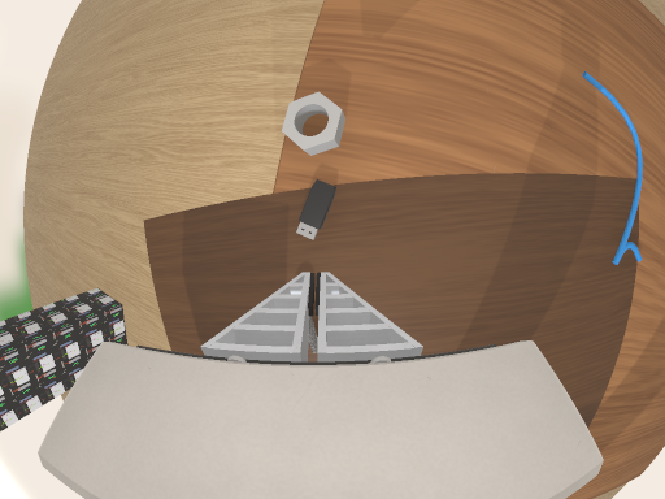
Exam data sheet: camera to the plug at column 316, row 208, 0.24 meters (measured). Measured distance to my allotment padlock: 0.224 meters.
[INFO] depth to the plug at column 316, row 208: 0.24 meters
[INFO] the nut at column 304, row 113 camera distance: 0.225 meters
